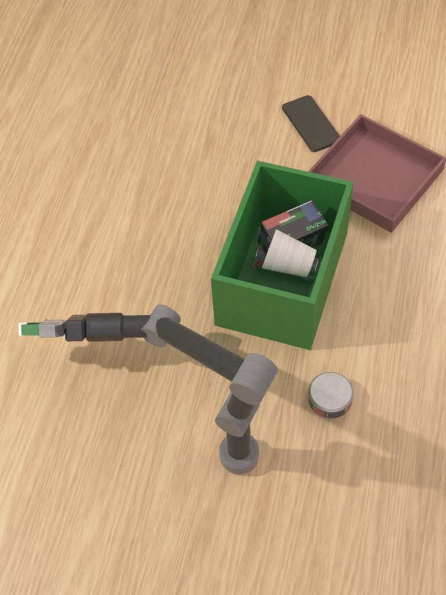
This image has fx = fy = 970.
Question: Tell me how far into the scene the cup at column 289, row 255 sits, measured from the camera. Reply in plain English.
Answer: It's 6 ft away.

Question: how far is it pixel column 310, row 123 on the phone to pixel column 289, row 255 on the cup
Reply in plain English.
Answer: Roughly 1.7 ft in a straight line.

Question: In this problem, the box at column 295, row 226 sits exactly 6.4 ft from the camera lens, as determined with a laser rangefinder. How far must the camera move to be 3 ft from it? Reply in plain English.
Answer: Going by the figure you gave, it's 3.4 ft.

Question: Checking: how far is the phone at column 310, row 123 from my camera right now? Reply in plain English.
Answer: The depth is 7.4 ft.

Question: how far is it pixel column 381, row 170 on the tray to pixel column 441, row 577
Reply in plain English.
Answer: Straight line: 3 ft.

